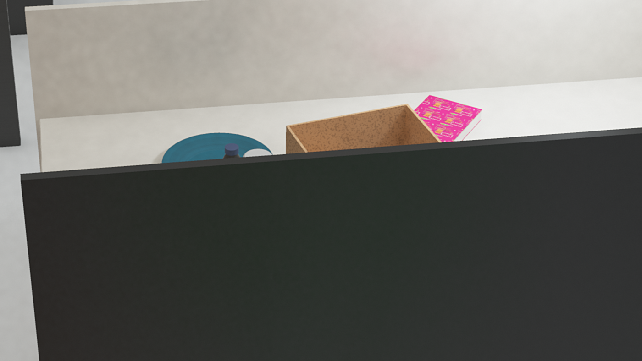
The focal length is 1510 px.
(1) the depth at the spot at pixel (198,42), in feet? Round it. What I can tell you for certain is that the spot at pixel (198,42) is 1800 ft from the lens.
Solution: About 12 ft, going by the photo. Is 1800 ft a typo?
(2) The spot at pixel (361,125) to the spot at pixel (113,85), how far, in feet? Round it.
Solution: Approx. 2 ft
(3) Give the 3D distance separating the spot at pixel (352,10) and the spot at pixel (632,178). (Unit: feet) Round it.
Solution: Approx. 4 ft
